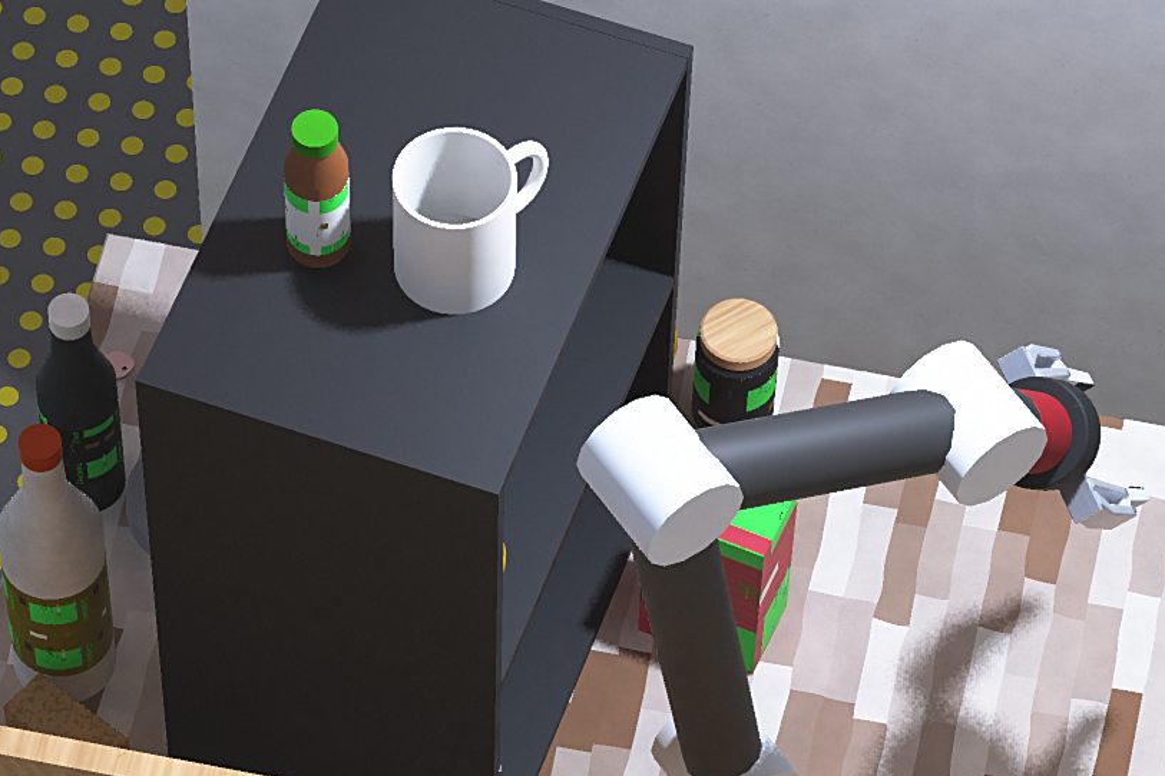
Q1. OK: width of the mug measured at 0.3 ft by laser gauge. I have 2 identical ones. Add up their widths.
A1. 0.6 ft.

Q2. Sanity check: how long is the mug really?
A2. 0.4 ft.

